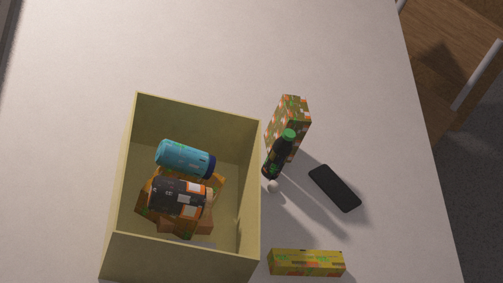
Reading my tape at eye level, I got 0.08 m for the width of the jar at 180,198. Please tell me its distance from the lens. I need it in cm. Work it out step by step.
Actual size ≈ 8.0 cm (as stated)
Opposite edges: (176, 216), (184, 180)
Size in pixels = √((184 - 176)² + (216 - 180)²) = 37 px
Focal length ≈ 820 px
Depth = focal length · actual size / size in pixels = 820 · 8.0 / 37 = 177.3 cm
